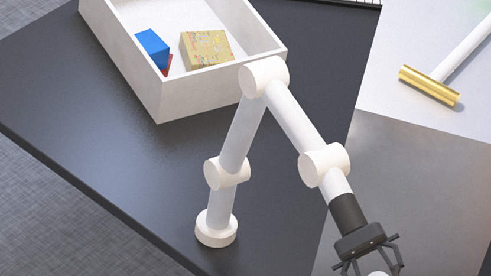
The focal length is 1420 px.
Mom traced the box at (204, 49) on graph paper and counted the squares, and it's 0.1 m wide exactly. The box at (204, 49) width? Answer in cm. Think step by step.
True span ~ 10.0 cm (your figure)
So the width is 10.0 cm.
